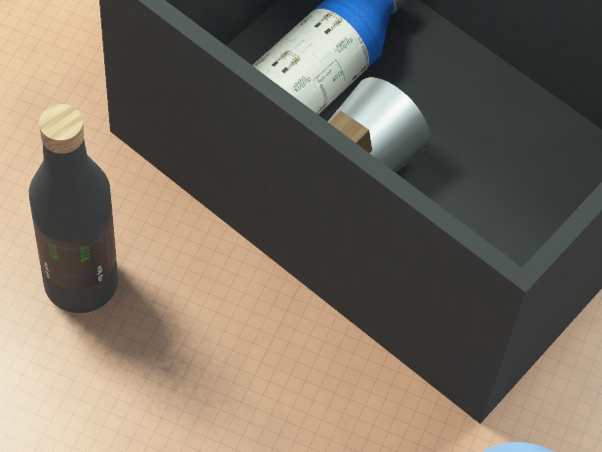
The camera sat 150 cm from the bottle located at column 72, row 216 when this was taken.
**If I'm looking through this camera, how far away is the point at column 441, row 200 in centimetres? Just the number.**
173

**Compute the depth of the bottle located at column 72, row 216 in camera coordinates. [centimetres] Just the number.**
150

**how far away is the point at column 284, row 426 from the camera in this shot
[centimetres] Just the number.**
160

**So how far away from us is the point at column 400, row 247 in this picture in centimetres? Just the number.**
148

